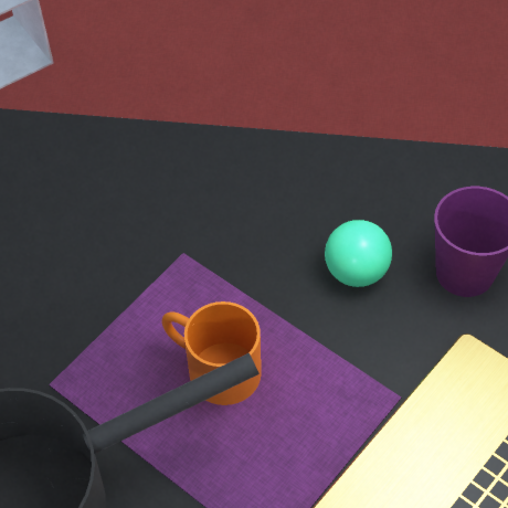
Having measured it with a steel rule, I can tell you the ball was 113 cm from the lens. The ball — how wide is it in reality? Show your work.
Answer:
Distance: about 113.0 cm (from the question)
Edge pixels: (325, 253), (391, 253)
Span in the image = 391 - 325 = 66 px
Focal length: about 1060 px
Real span = distance * span in the image / focal length = 113.0 * 66 / 1060 = 7.0 cm
